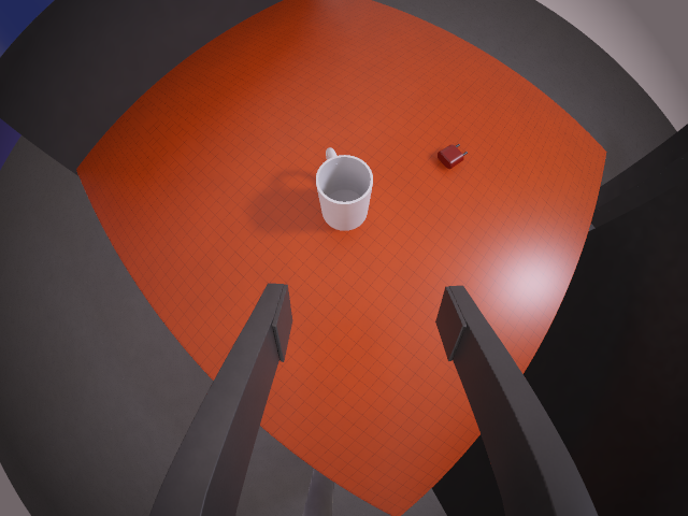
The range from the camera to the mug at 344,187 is 409 mm.
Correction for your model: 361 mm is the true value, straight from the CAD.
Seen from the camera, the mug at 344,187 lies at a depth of 361 mm.
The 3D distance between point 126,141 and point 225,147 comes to 258 mm.
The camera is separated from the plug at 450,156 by 364 mm.
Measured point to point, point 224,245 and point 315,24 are 537 mm apart.
